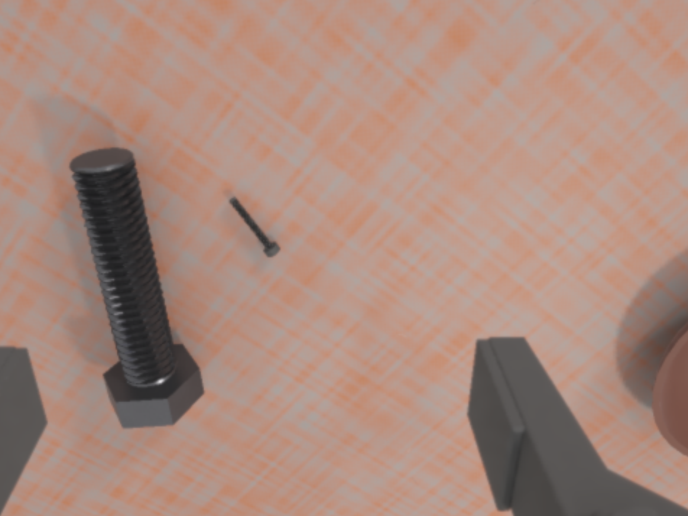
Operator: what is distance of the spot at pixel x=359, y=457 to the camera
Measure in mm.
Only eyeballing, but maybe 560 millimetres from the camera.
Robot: ~278 millimetres
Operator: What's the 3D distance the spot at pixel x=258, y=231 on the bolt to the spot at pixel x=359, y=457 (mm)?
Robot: ~120 millimetres
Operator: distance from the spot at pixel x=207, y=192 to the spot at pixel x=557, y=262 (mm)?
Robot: ~130 millimetres
